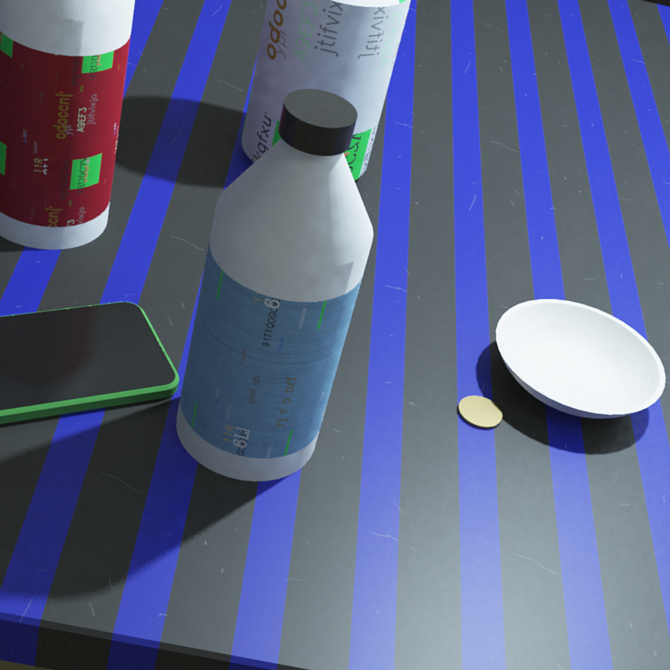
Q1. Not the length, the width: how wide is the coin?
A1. roughly 2.3 centimetres

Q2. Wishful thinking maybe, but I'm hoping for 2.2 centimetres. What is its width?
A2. roughly 2.3 centimetres

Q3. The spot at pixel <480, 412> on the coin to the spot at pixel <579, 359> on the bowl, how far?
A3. roughly 8.4 centimetres

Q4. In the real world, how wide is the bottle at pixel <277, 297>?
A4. roughly 6.6 centimetres

